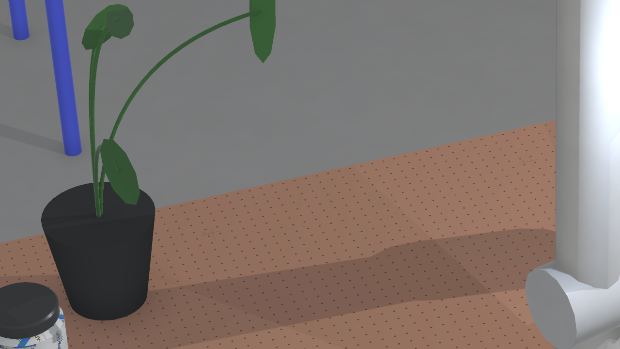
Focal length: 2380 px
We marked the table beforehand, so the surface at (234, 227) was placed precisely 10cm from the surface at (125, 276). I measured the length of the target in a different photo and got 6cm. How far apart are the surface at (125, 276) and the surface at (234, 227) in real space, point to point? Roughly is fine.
10cm

